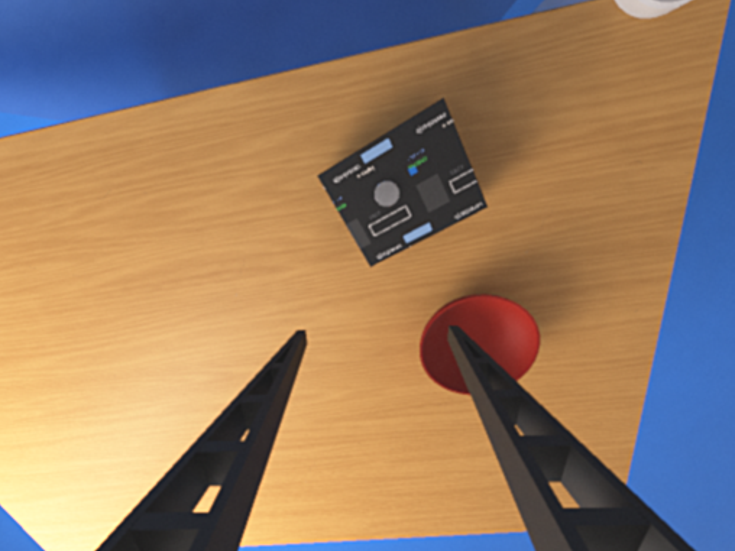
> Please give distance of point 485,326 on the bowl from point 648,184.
23.8 centimeters
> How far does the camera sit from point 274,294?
38.2 centimeters
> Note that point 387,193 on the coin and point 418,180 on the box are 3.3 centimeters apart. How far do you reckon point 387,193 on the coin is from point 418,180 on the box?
3.3 centimeters
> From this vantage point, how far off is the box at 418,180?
27.4 centimeters
